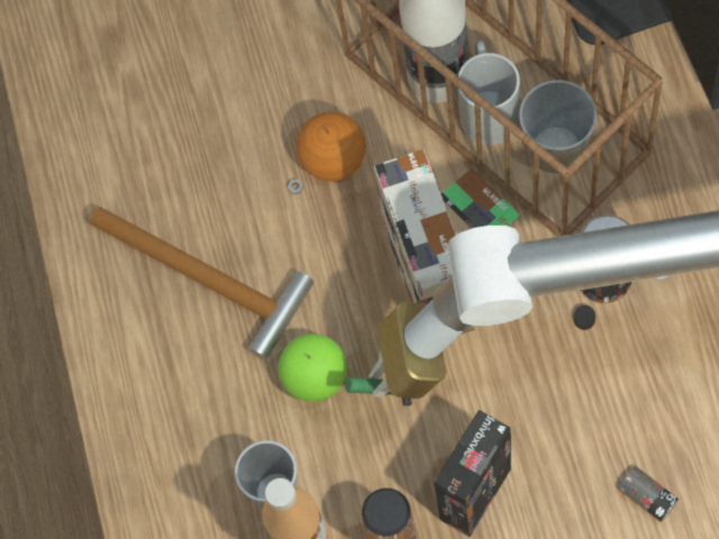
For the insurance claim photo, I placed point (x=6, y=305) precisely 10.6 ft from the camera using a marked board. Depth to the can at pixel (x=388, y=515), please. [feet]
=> Approx. 6.9 ft.
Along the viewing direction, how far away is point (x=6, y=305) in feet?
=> 10.6 ft.
